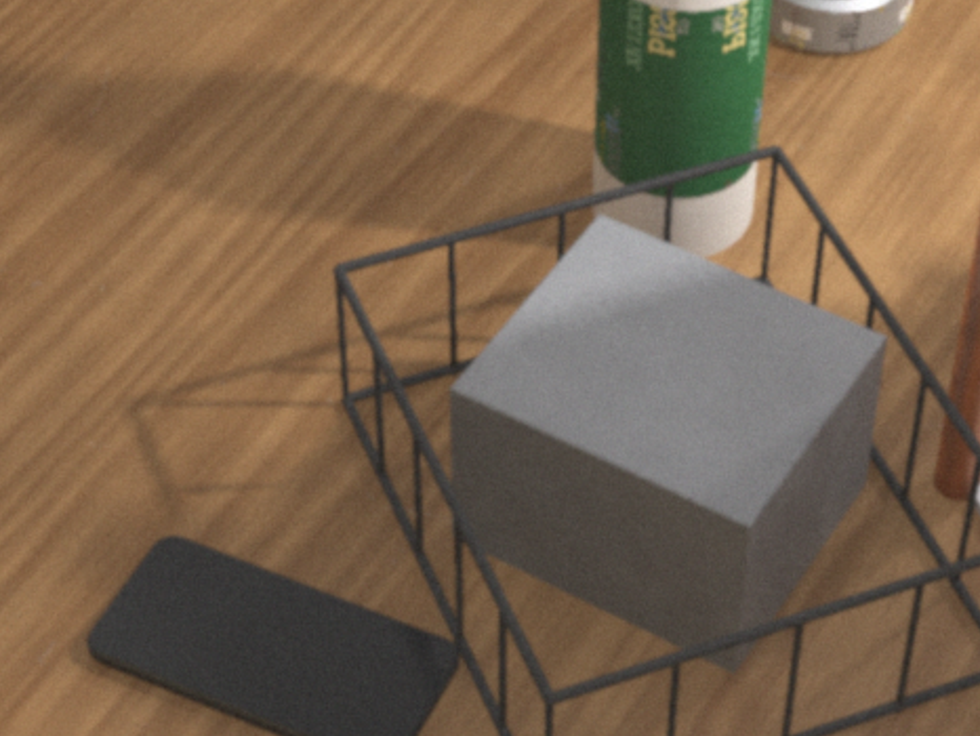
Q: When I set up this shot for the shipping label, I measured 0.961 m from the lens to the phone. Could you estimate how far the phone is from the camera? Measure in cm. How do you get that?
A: Distance ≈ 96.1 cm (from the question)
There's nothing to calculate: the depth is 96.1 cm.
